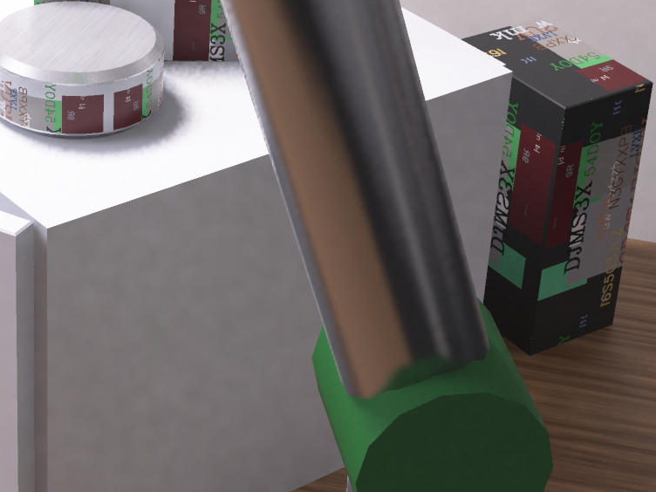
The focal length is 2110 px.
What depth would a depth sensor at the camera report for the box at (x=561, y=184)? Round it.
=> 46 inches
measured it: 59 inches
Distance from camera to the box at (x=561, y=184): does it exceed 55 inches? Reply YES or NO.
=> YES
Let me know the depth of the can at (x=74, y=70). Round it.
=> 48 inches
